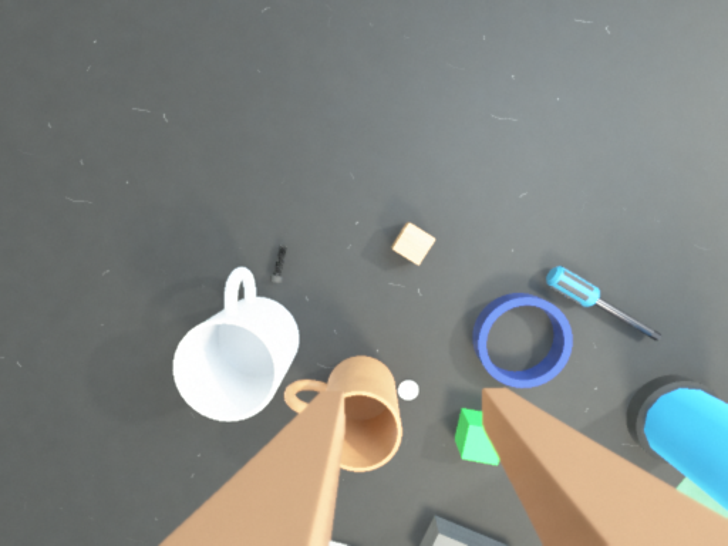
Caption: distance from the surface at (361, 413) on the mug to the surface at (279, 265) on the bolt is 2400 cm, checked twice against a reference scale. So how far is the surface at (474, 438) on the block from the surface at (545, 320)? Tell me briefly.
Estimated: 13.9 cm.
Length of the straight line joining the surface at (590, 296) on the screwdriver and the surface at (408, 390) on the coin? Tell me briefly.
About 20.2 cm, straight-line.
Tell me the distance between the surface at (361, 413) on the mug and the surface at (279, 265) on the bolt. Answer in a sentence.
It looks closer to 17.8 cm, so I'd double-check that 2400 cm.
